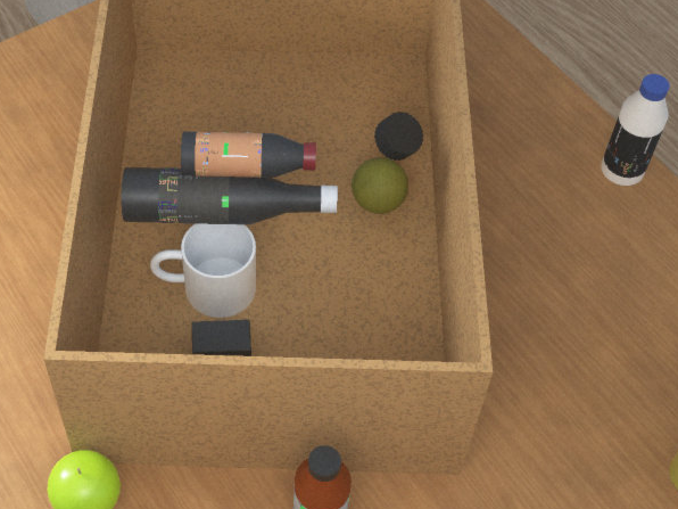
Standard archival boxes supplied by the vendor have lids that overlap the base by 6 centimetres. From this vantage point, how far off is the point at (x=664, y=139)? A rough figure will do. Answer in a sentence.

The range from the camera to the point at (x=664, y=139) is 263 centimetres.

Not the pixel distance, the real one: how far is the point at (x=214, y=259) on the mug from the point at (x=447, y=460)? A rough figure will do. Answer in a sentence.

Measured point to point, the point at (x=214, y=259) on the mug and the point at (x=447, y=460) are 36 centimetres apart.

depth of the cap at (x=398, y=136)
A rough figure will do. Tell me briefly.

The cap at (x=398, y=136) is at a depth of 140 centimetres.

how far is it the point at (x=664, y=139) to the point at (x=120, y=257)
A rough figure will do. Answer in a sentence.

The 3D distance between the point at (x=664, y=139) and the point at (x=120, y=257) comes to 160 centimetres.

